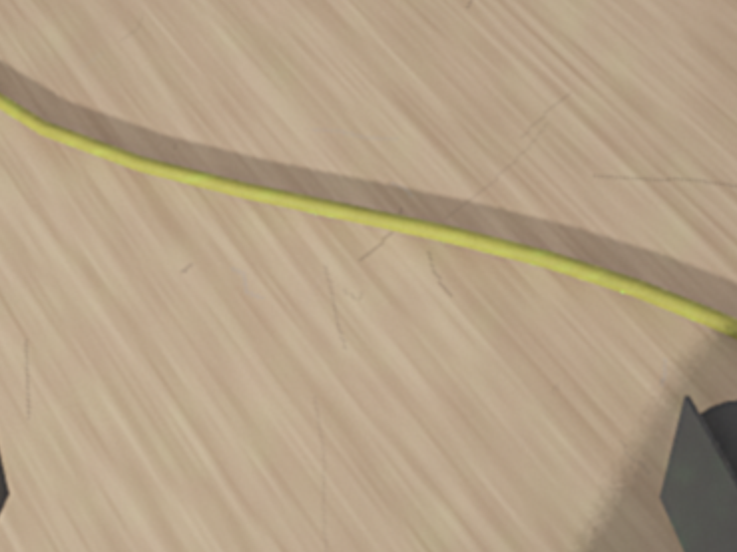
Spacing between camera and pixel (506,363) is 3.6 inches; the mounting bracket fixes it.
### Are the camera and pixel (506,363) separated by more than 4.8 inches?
no

